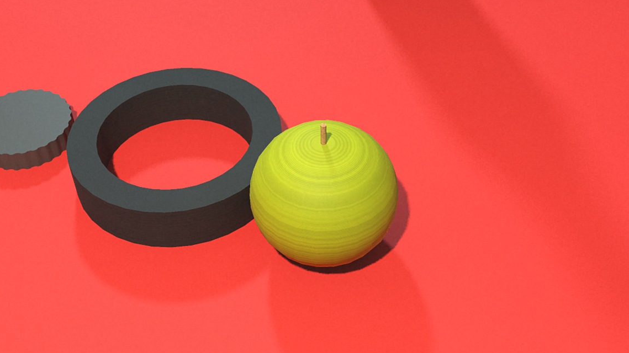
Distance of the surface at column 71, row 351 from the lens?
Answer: 14.5 inches
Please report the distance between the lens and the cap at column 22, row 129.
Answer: 17.7 inches
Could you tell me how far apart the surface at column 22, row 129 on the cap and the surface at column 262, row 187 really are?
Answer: 6.1 inches
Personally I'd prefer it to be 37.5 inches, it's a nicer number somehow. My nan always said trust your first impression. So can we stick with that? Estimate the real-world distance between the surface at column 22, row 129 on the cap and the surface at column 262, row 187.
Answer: 6.1 inches
